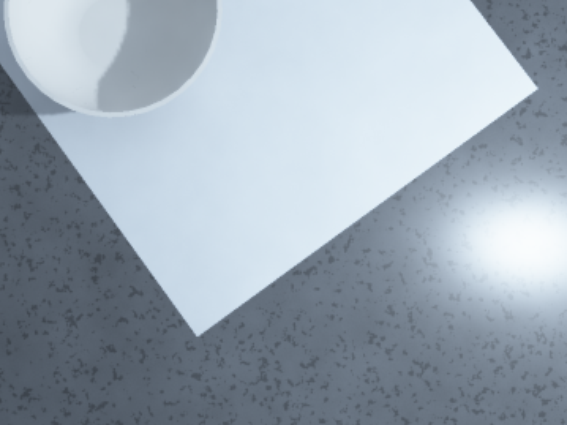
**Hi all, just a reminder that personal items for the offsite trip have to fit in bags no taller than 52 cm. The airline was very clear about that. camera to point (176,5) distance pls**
About 35.3 cm

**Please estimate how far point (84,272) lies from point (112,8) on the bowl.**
About 18.2 cm

